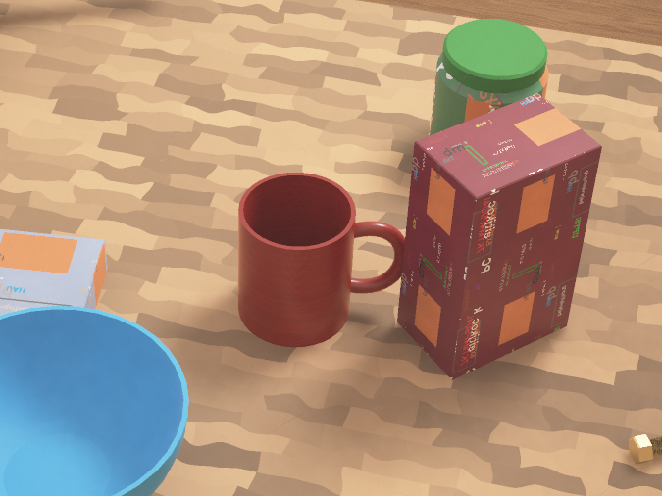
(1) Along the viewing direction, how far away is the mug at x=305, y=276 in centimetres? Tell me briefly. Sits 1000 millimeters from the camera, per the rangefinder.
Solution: Based on your figure, 100 cm.
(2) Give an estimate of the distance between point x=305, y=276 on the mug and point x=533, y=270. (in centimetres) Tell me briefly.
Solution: I get 14 cm.
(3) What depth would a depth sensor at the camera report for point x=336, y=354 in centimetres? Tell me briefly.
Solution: It's 103.9 cm away.
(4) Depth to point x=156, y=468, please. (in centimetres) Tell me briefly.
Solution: 87.9 cm from the camera.
